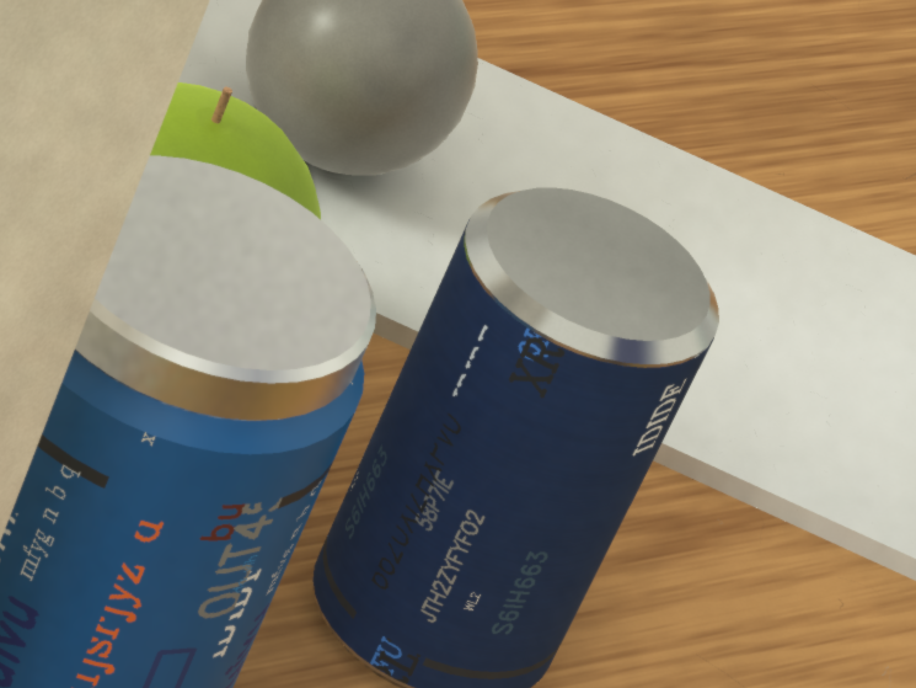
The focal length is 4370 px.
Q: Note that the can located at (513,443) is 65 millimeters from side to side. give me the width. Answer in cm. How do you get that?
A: Real size = 6.5 cm (your figure)
Answer: 6.5 cm
